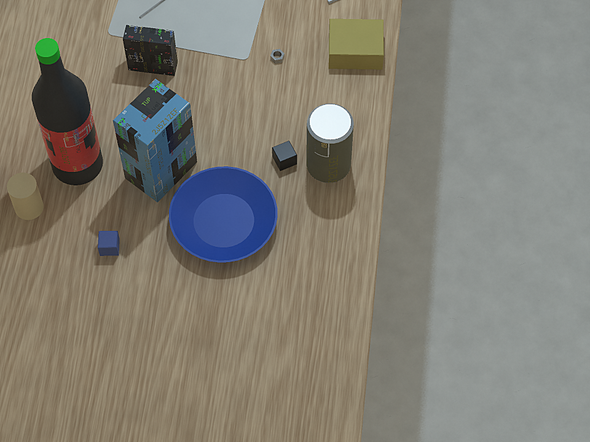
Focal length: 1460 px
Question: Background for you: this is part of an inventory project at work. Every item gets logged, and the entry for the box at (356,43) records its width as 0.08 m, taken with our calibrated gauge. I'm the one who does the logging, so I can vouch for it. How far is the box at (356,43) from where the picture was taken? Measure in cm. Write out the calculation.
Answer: Real span = 8.0 cm, as given
Edges: (329, 43), (383, 43)
Span in the image = 383 - 329 = 54 px
Distance = focal length * real span / span in the image = 1460 * 8.0 / 54 = 216.3 cm
